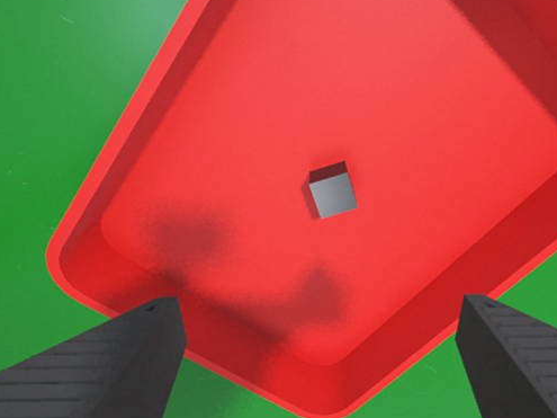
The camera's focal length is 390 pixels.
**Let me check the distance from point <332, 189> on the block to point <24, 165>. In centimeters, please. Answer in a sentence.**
Measured in 3D, the distance from point <332, 189> on the block to point <24, 165> is 18.6 cm.

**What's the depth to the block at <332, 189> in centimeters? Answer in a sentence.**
Relative to the camera, the block at <332, 189> sits at a depth of 21.9 cm.

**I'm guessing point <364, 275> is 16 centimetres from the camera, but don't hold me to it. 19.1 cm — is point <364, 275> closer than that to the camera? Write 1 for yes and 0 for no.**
0

